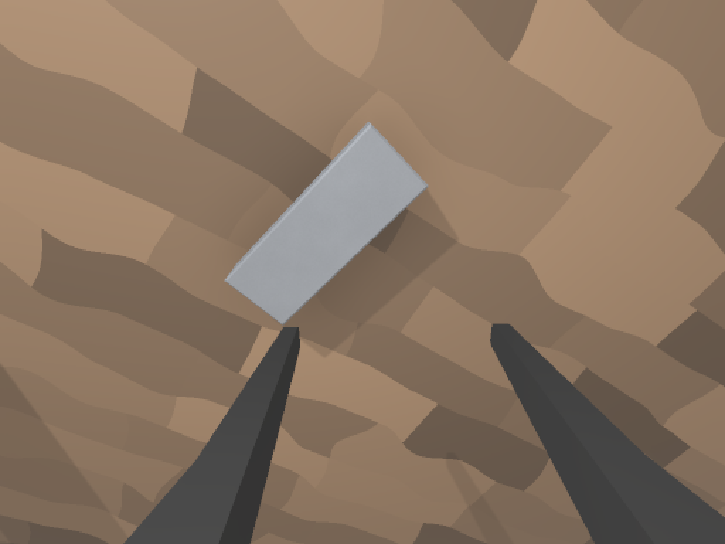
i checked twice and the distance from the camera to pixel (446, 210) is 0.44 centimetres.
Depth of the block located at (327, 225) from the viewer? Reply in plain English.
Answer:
Maybe 18.6 centimetres.
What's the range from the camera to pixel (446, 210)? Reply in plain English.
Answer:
I think there's been a mix-up: it looks like 21.2 centimetres, not 0.44 centimetres.
